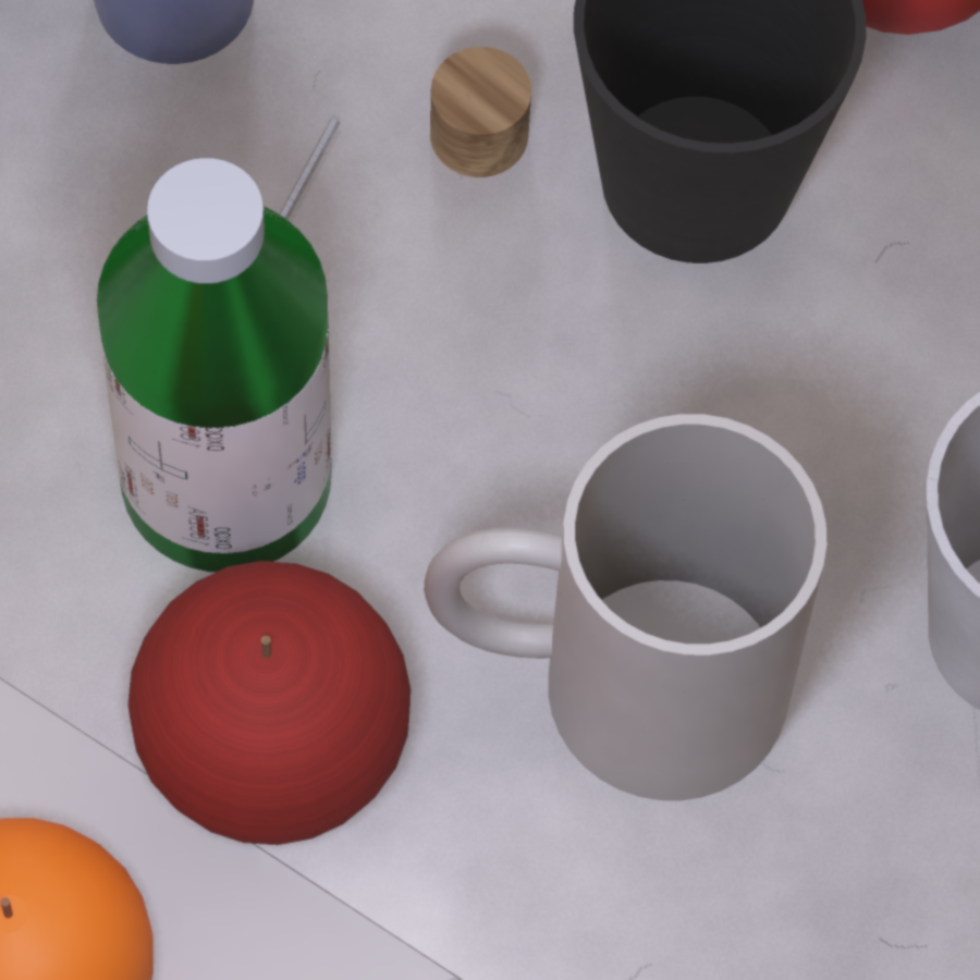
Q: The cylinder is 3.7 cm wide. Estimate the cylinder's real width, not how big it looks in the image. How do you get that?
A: Physical span = 3.7 cm (from the question)
No estimate is needed, so the answer is 3.7 cm.
